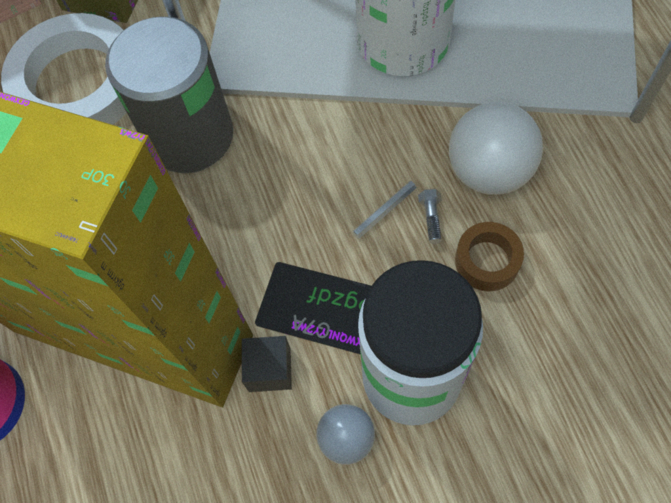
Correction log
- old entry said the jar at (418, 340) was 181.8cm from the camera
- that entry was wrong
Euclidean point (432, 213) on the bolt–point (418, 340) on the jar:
19.3cm.
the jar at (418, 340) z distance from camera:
40.1cm.
